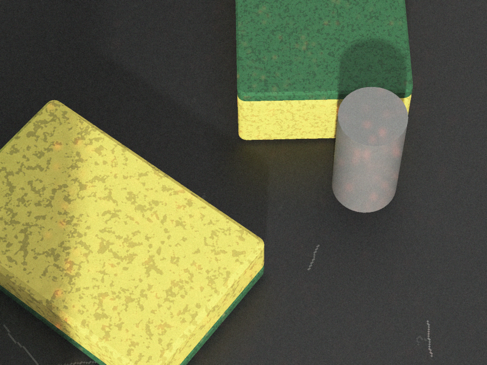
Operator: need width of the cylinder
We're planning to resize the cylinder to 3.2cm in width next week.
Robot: 2.6cm or so.
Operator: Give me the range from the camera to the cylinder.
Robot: The depth is 52.4cm.
